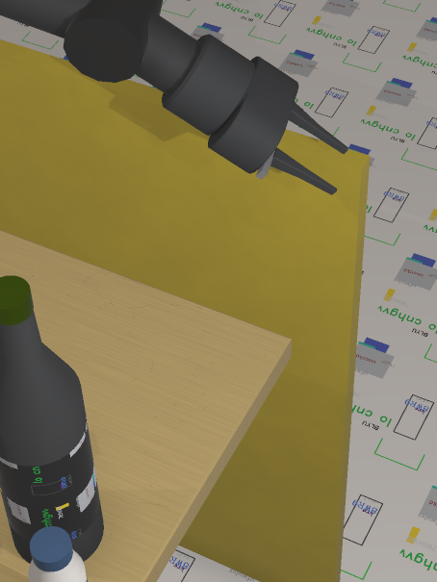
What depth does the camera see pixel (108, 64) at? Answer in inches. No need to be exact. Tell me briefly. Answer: Close to 45 inches.
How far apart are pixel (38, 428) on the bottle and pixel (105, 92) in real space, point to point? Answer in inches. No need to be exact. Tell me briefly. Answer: Somewhere around 19 inches.
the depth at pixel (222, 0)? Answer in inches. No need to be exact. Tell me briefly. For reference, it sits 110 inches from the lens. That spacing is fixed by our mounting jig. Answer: It's 110 inches, as stated.
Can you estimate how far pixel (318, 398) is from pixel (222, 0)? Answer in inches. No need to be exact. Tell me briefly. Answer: 56 inches
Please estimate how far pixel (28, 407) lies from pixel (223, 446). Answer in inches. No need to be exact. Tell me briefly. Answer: 11 inches
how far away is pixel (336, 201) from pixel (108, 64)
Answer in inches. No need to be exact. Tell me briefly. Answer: It comes to 11 inches.
